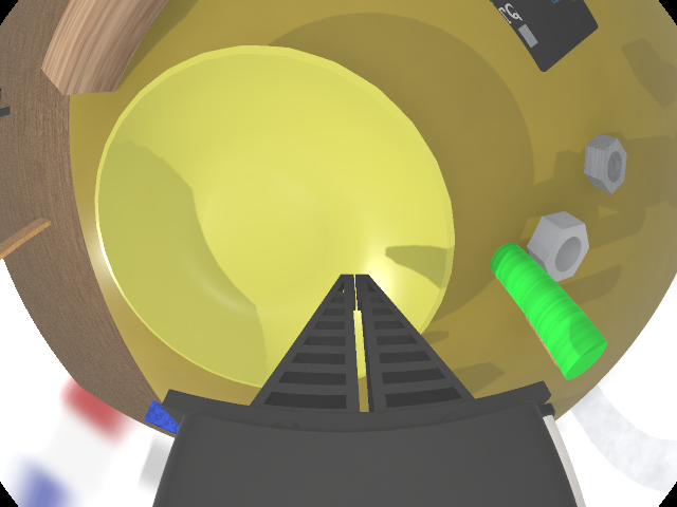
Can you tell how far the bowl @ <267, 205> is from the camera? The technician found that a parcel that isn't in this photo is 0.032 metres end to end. 0.12 metres
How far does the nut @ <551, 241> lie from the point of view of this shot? 0.11 metres
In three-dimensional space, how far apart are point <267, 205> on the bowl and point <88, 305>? 2.395 metres
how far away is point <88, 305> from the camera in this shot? 1.33 metres
